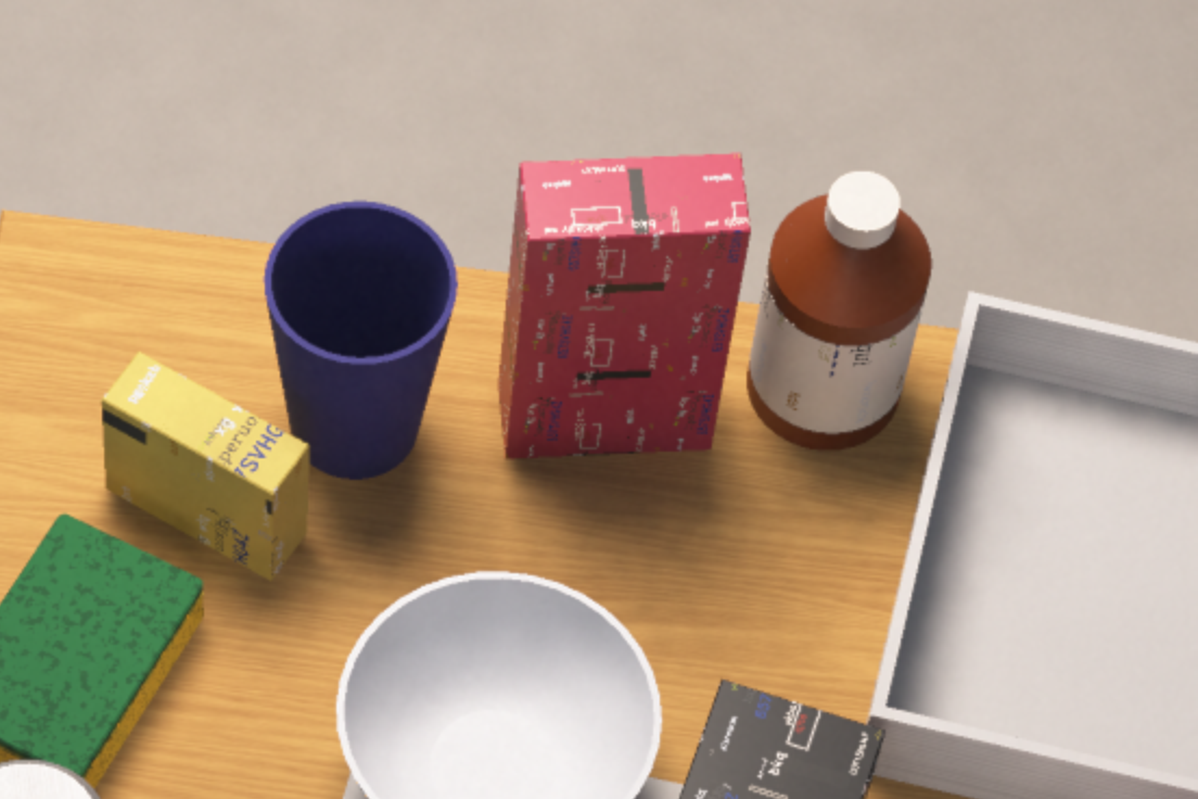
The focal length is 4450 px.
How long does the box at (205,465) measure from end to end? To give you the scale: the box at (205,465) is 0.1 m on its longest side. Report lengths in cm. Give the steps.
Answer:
Real size = 10.0 cm (from the question)
So the length is 10.0 cm.
